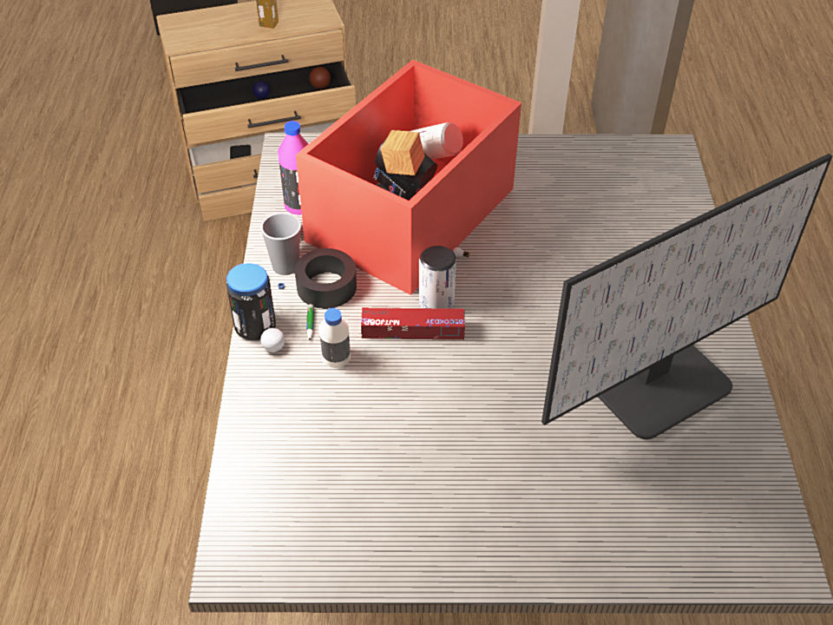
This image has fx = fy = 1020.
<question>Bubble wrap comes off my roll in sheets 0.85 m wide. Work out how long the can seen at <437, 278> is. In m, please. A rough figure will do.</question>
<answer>0.1</answer>
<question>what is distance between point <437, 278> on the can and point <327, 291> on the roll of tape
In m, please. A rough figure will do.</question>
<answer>0.2</answer>
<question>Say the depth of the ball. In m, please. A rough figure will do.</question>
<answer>1.8</answer>
